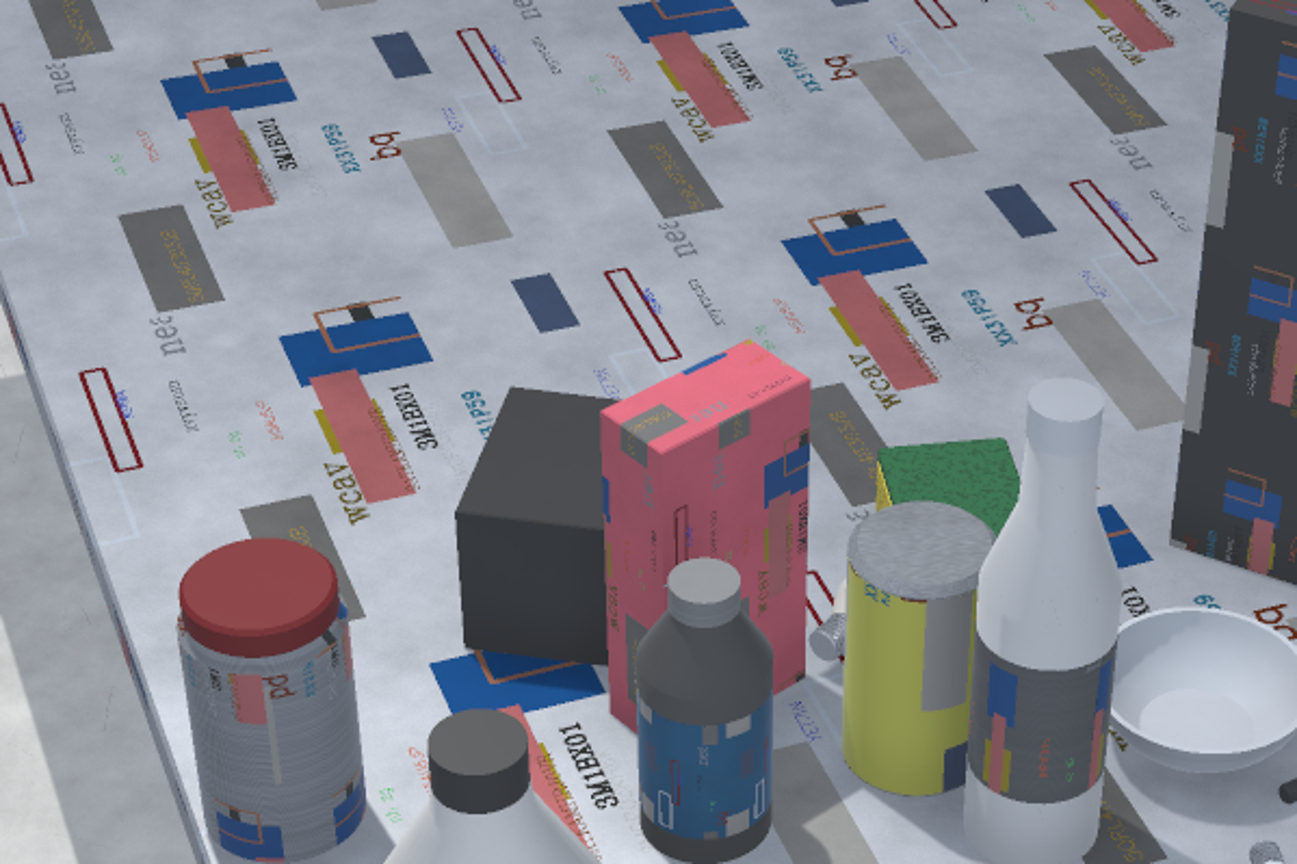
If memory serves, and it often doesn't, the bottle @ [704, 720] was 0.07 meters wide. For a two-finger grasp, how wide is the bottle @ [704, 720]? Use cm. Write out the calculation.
Depth ≈ 129.8 cm
Endpoints: (637, 711), (771, 711)
Span in pixels = 771 − 637 = 134 px
Focal length ≈ 3090 px
True span = depth × span in pixels / focal length = 129.8 × 134 / 3090 = 5.6 cm
